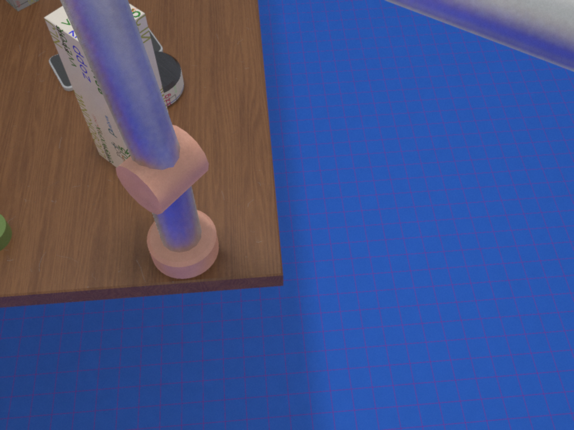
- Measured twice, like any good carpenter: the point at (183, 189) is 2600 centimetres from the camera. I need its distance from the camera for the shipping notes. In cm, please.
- About 58.4 centimetres, going by the photo. Is 2600 centimetres a typo?
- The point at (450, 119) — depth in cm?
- 170.1 centimetres
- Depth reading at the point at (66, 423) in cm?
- 126.2 centimetres
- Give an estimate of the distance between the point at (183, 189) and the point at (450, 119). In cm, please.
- 126.3 centimetres
